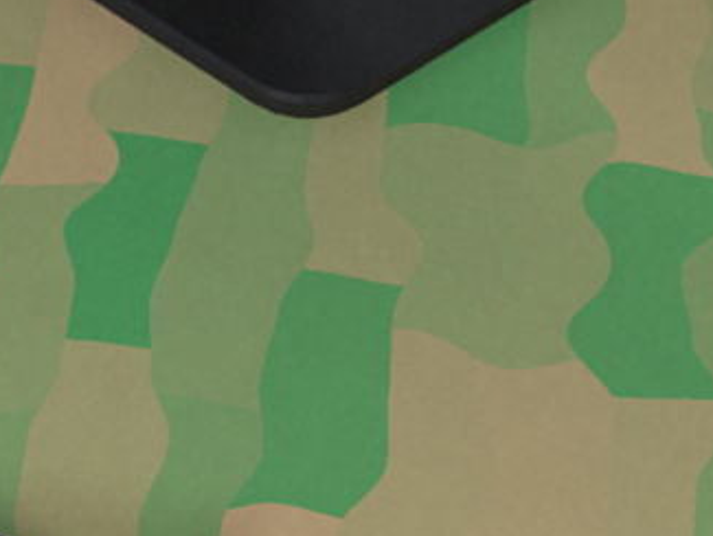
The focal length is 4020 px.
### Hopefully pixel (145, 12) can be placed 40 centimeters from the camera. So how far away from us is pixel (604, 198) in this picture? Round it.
132 centimeters

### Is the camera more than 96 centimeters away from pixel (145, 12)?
Yes

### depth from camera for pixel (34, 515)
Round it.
120 centimeters

